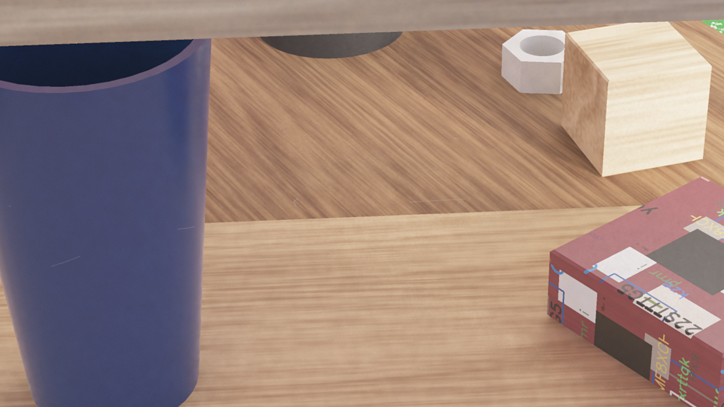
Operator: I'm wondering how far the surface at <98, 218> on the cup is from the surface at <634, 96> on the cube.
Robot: They're about 9.1 in apart.
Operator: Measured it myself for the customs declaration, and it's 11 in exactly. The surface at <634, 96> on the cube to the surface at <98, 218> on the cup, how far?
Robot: Based on your figure, 11 in.
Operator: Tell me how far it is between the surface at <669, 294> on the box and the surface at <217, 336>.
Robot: I get 6.2 in.
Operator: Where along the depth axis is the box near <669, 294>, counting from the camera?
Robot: 24.2 in from the camera.
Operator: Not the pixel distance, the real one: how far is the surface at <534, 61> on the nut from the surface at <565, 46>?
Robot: Straight line: 1.5 in.
